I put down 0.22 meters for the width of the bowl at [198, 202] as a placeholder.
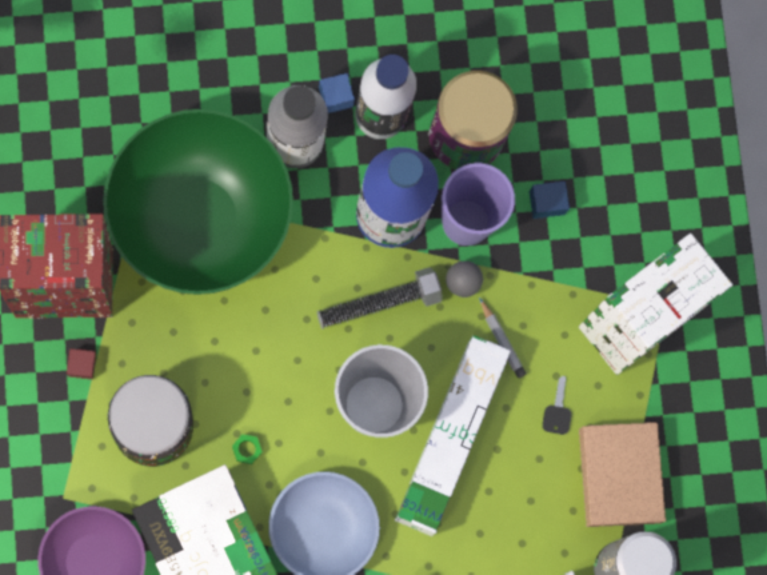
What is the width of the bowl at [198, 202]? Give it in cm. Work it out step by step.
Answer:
Depth ≈ 209.4 cm
Edge pixels: (132, 267), (263, 136)
Span in pixels = √((263 − 132)² + (267 − 136)²) = 185 px
Focal length ≈ 2180 px
Real span = depth × span in pixels ÷ focal length = 209.4 × 185 ÷ 2180 = 17.8 cm
